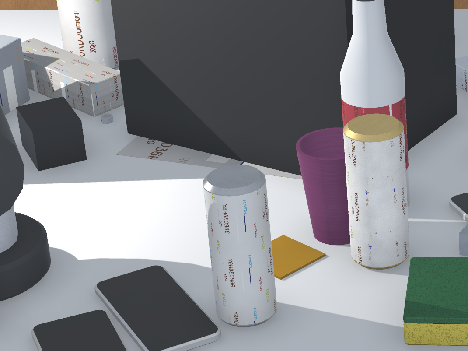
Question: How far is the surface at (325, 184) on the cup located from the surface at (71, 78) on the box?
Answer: 0.46 metres

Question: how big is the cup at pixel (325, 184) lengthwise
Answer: 0.11 metres

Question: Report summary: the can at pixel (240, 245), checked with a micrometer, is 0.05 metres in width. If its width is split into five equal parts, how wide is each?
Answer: 0.01 metres

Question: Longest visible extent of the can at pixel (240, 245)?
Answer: 0.13 metres

